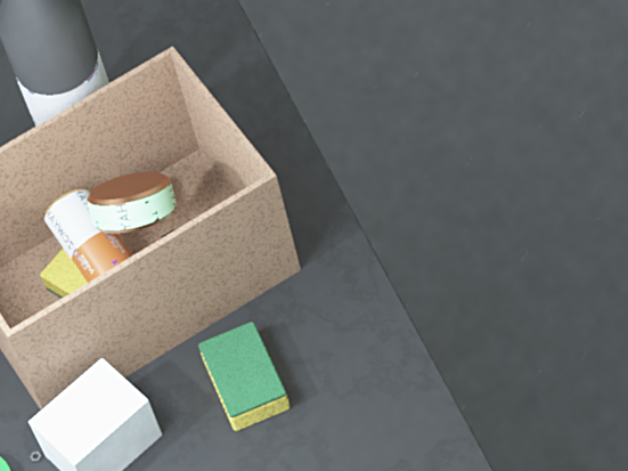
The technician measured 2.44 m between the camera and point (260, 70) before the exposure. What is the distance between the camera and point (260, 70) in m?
2.44 m

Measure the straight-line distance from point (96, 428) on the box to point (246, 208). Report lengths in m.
0.26 m

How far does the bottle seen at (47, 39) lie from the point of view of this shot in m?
2.19 m

